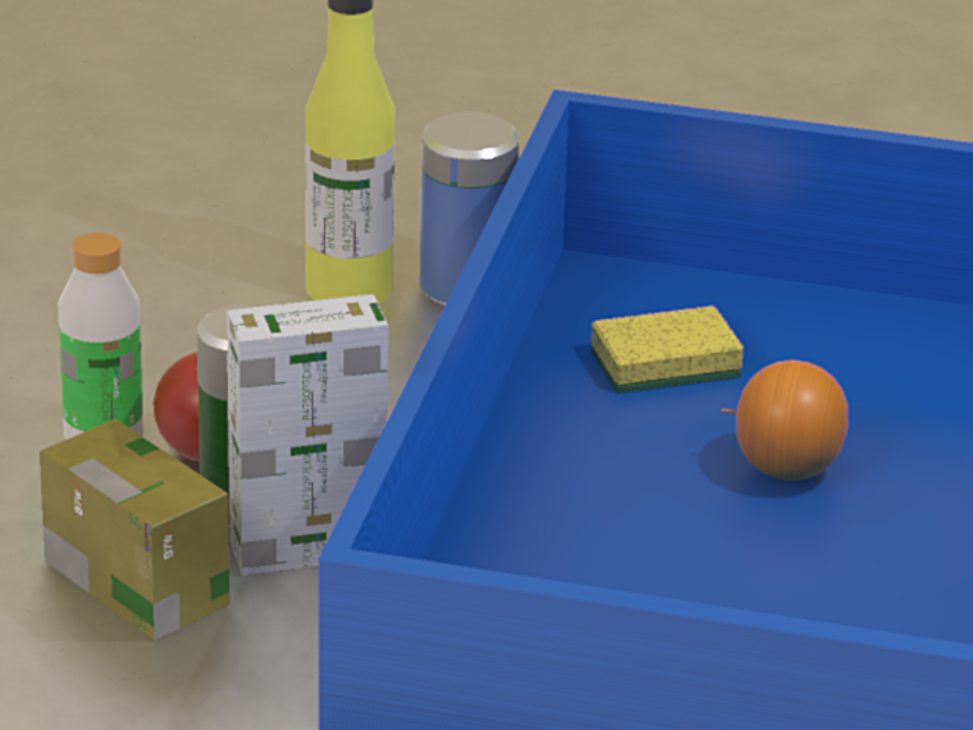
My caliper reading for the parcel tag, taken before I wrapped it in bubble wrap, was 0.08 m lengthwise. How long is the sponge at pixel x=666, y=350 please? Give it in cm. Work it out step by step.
Distance ≈ 227.0 cm
Edges: (595, 358), (737, 340)
Span in the image = √((737 - 595)² + (358 - 340)²) = 143 px
Focal length ≈ 3430 px
True span = distance × span in the image / focal length = 227.0 × 143 / 3430 = 9.5 cm
